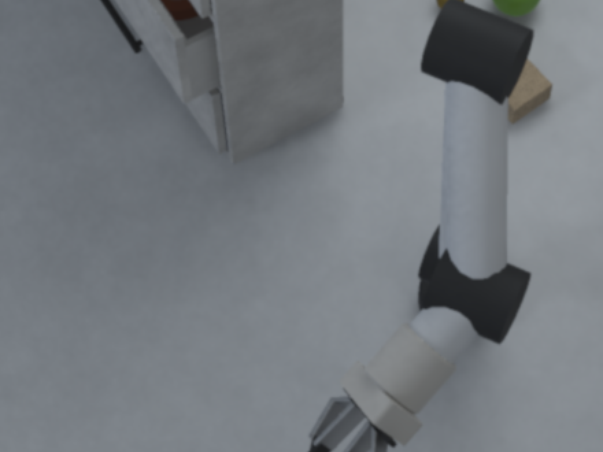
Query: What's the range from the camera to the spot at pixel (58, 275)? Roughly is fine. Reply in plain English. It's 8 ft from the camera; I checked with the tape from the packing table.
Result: You said it's 8 ft.
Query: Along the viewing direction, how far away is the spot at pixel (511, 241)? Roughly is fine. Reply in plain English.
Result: It's 8 ft away.
